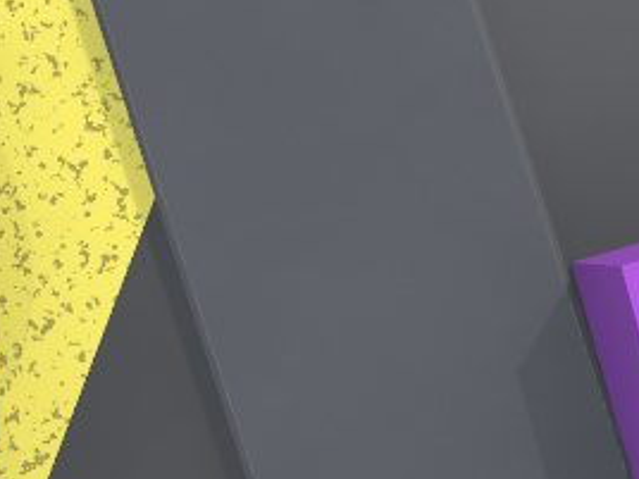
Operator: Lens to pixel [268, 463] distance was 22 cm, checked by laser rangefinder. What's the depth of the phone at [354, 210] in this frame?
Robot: 22 cm.
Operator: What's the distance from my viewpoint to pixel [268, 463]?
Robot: 22 cm.
